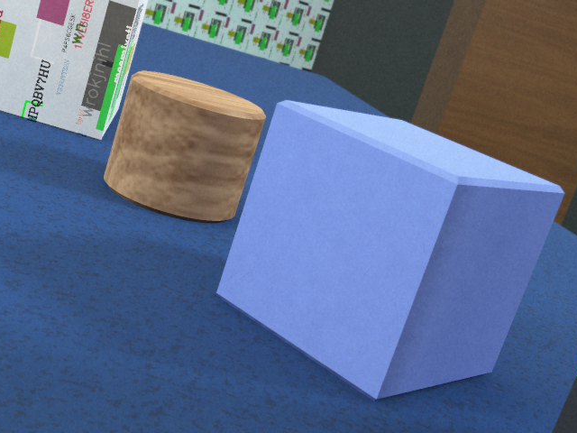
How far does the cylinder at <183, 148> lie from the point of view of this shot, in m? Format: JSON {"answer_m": 0.266}
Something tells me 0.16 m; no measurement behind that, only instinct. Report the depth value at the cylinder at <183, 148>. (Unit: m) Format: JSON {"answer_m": 0.266}
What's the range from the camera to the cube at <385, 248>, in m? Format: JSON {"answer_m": 0.189}
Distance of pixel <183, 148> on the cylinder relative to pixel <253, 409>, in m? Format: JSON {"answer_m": 0.112}
